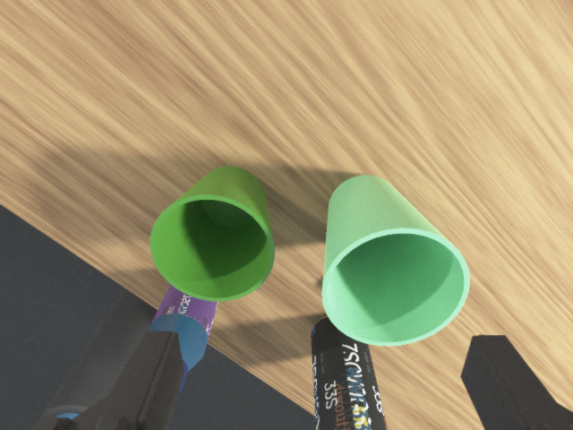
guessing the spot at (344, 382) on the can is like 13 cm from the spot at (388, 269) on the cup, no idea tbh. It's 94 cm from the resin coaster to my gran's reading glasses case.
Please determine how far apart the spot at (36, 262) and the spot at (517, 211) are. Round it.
I get 145 cm.
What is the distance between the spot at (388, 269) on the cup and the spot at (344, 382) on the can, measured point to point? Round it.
Looks like 9 cm.
